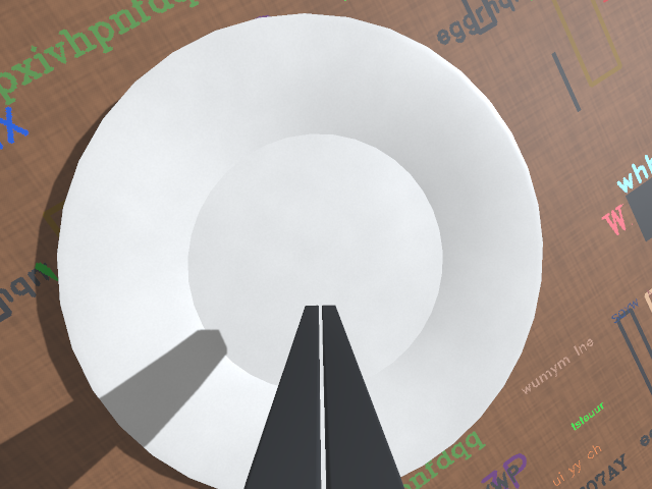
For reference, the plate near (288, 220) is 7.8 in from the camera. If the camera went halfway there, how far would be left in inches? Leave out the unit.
3.9

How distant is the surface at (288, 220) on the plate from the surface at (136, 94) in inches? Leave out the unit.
3.4

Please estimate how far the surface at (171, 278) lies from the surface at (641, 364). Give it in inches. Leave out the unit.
11.6

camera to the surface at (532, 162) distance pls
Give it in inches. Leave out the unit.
8.9

